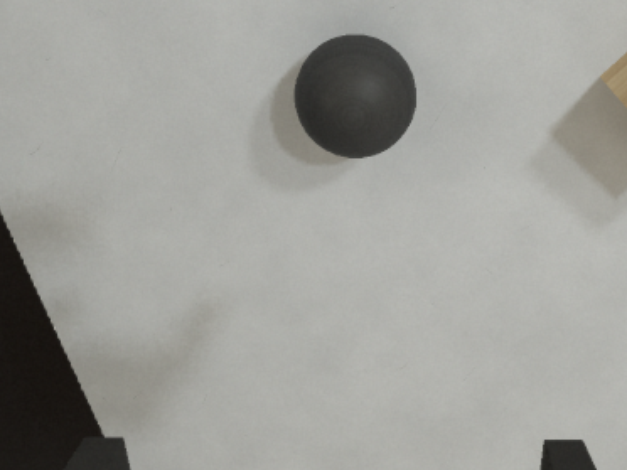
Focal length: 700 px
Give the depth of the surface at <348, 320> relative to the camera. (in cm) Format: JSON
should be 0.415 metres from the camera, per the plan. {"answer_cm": 42.5}
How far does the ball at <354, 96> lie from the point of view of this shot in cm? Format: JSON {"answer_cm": 29.8}
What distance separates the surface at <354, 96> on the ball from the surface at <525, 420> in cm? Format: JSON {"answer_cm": 26.5}
